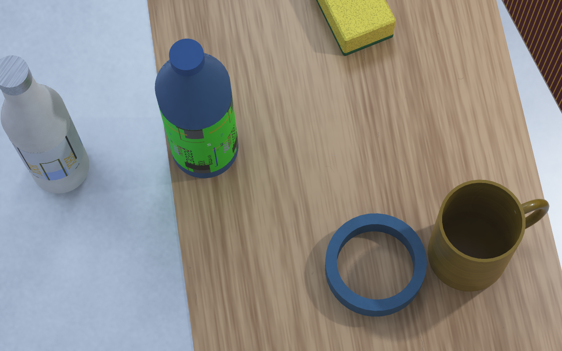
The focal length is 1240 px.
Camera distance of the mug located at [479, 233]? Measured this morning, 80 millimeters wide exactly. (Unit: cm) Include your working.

Physical size = 8.0 cm (as stated)
Endpoints: (442, 203), (513, 254)
Size in the image = sqrt((513 - 442)^2 + (254 - 203)^2) = 87 px
Distance from the camera = focal length * physical size / size in the image = 1240 * 8.0 / 87 = 114.0 cm
